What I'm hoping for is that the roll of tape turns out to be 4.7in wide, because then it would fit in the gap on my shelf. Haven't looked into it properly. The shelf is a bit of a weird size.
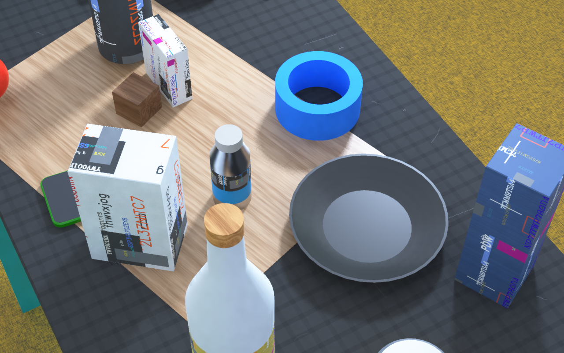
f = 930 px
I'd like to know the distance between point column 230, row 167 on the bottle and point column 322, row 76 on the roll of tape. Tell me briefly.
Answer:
Estimated: 9.2in.
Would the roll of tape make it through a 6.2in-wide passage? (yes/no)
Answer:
yes
